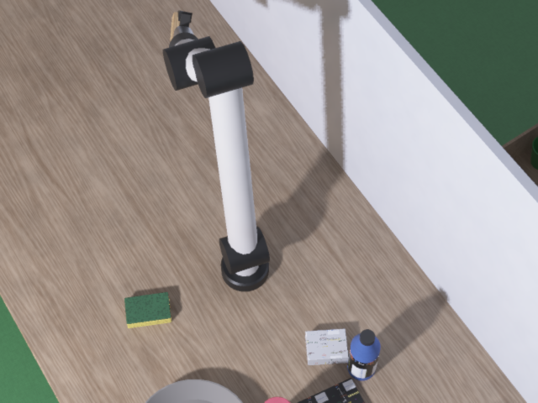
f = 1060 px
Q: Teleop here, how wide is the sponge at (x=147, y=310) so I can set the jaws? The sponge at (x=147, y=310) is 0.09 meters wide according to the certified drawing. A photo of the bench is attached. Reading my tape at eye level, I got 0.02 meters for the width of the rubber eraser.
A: 0.09 meters
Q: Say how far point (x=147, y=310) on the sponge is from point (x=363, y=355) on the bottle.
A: It comes to 0.46 meters.
